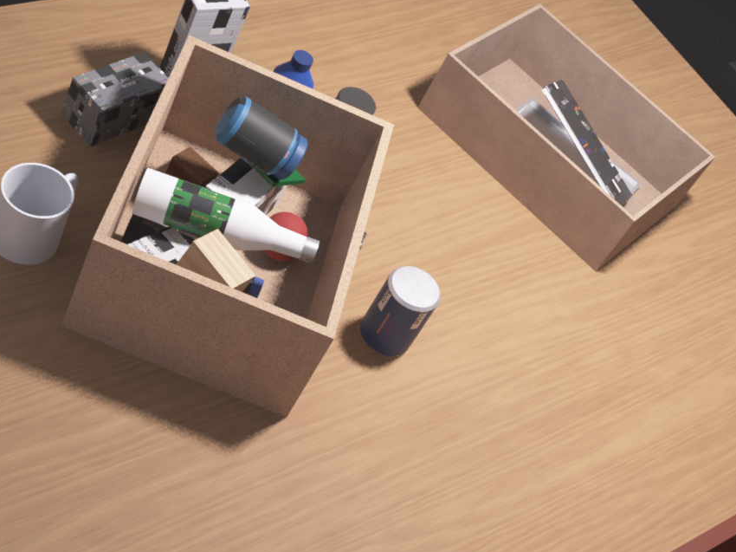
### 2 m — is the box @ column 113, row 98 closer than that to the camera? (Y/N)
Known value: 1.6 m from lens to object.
Y

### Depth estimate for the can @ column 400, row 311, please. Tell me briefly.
1.5 m from the camera.

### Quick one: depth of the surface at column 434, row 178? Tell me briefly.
Depth: 1.8 m.

